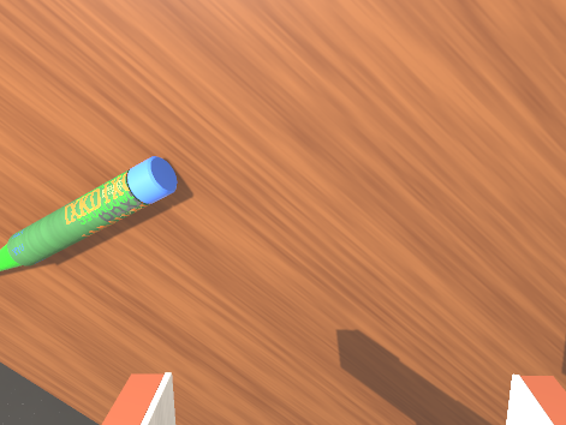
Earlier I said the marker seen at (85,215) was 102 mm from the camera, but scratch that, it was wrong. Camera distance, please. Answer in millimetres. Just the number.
224

